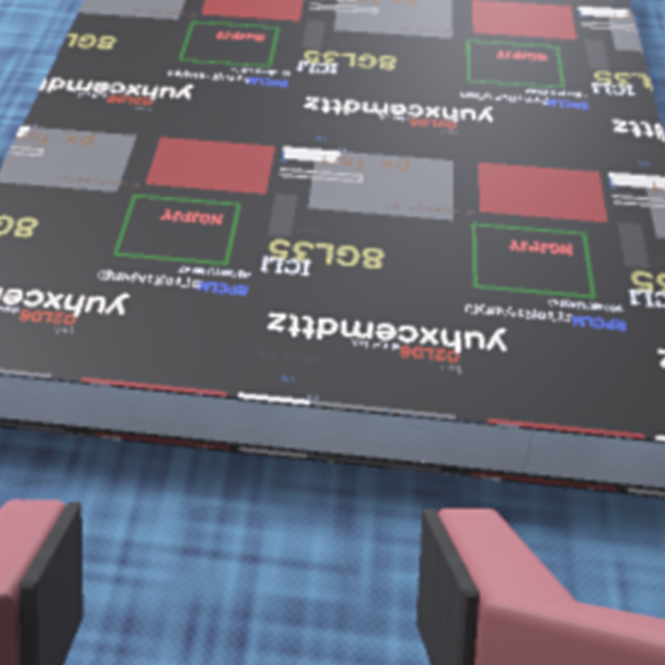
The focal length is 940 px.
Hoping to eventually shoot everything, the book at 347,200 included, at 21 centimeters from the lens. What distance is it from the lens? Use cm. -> About 22.5 cm
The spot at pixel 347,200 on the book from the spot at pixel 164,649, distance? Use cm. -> About 11.1 cm
